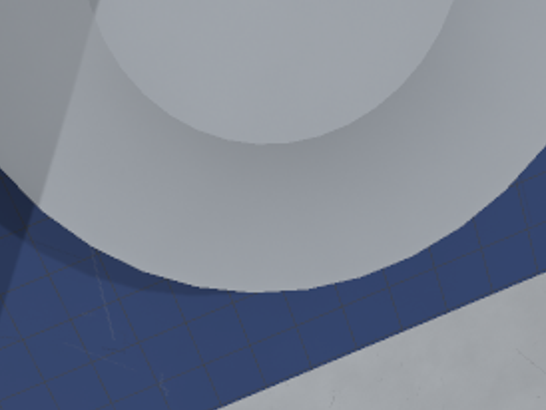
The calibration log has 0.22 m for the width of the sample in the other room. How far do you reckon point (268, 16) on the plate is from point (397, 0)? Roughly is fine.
0.03 m
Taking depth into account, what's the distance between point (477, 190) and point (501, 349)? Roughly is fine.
0.99 m
